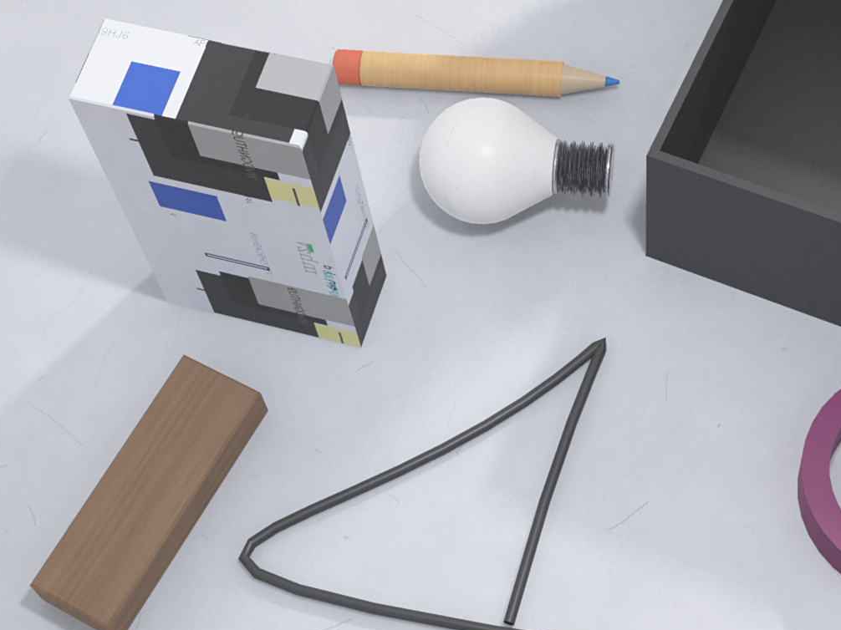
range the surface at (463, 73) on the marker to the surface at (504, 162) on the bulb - 3 inches.
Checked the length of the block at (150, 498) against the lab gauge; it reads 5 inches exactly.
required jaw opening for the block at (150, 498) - 2 inches.
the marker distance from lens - 36 inches.
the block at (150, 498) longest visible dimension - 5 inches.
